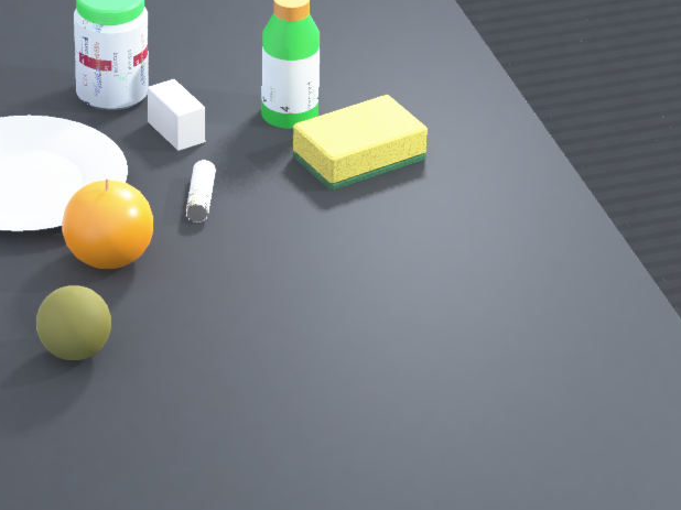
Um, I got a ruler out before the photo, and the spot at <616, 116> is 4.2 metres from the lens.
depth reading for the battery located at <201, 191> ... 2.47 metres
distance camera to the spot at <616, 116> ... 4.2 metres
